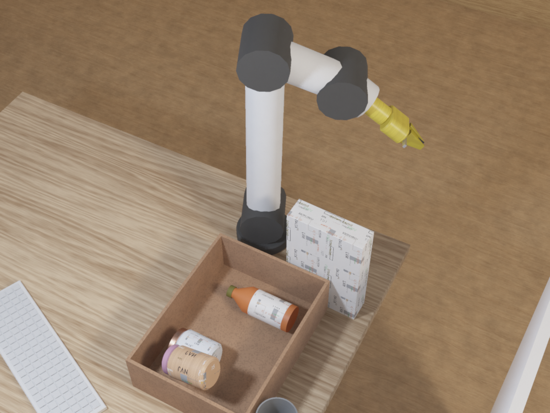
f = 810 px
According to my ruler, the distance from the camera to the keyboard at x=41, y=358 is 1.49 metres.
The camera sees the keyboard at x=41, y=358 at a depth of 1.49 metres.
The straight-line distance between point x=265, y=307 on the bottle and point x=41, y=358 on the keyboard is 0.42 metres.
